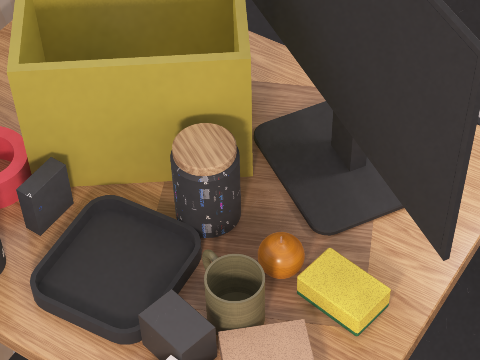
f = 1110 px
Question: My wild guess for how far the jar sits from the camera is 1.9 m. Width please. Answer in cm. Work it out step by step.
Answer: Depth ≈ 140.0 cm
Endpoints: (172, 181), (240, 179)
Apparent size = √((240 − 172)² + (181 − 179)²) = 68 px
Actual size = depth × apparent size / focal length = 140.0 × 68 / 1110 = 8.6 cm
